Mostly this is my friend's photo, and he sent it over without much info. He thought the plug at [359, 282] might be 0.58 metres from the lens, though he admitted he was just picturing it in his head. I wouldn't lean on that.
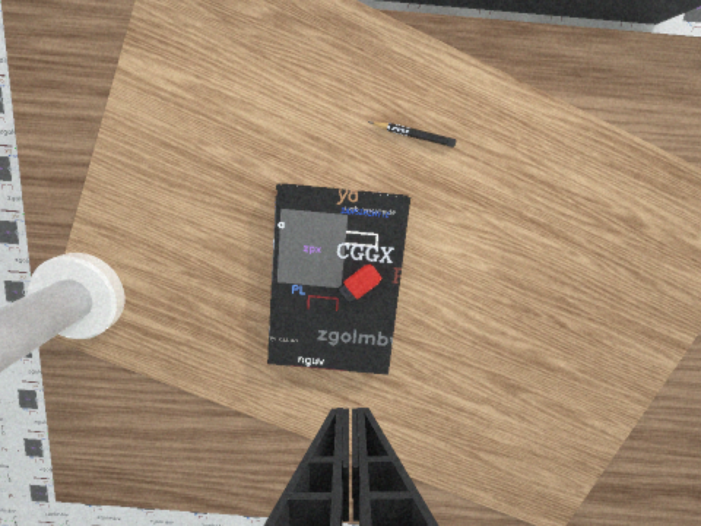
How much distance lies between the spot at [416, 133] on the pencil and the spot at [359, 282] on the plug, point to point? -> The vector from the spot at [416, 133] on the pencil to the spot at [359, 282] on the plug has a length of 0.152 metres.
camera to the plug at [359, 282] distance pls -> Relative to the camera, the plug at [359, 282] sits at a depth of 0.431 metres.
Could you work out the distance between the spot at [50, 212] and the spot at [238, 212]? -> Going straight from the spot at [50, 212] to the spot at [238, 212] covers 0.194 metres.
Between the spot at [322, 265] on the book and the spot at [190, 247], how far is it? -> The spot at [322, 265] on the book and the spot at [190, 247] are 0.14 metres apart.
